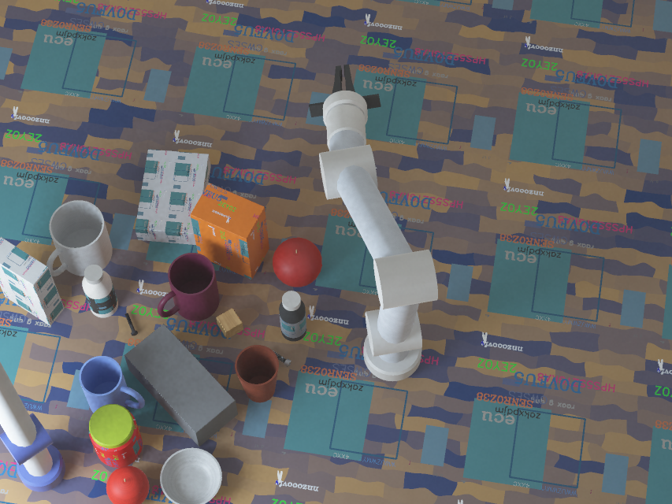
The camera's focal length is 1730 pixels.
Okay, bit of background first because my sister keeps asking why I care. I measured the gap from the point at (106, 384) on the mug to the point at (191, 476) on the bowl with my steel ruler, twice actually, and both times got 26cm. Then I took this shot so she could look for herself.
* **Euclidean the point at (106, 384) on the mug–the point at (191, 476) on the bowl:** 26cm
